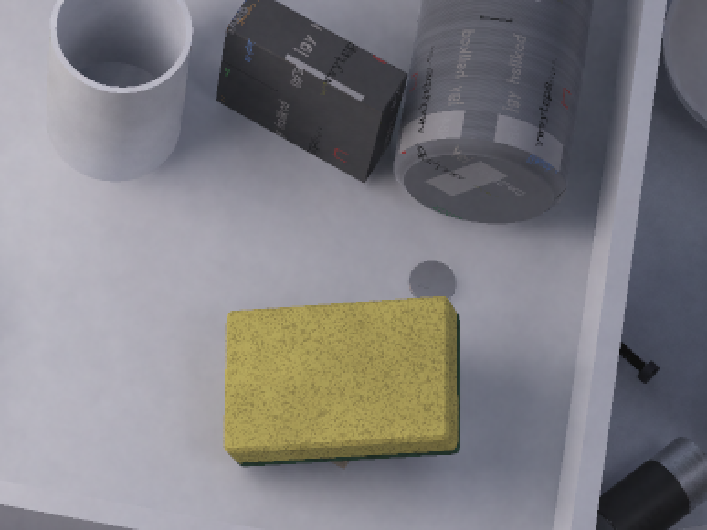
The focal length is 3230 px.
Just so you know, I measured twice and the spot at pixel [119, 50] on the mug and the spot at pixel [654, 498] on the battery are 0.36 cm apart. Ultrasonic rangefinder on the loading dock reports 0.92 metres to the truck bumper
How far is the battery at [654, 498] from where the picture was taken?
1.57 metres
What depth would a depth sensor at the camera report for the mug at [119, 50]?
1.65 metres
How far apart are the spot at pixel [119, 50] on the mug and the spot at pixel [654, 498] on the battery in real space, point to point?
It looks closer to 0.36 metres, so I'd double-check that 0.36 cm.
